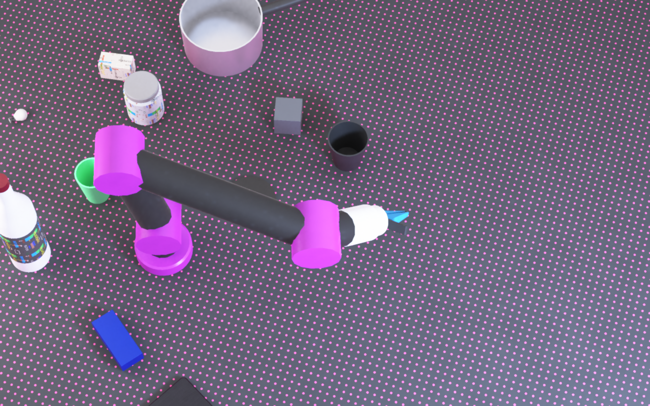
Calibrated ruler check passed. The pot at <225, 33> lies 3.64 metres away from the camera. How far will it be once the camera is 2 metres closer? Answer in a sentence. Going by the figure you gave, it's 1.64 metres.
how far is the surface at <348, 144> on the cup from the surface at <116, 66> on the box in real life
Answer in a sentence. I get 0.66 metres.
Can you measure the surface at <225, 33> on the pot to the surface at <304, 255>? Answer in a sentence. I get 0.97 metres.
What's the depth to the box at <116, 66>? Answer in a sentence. It's 3.51 metres away.
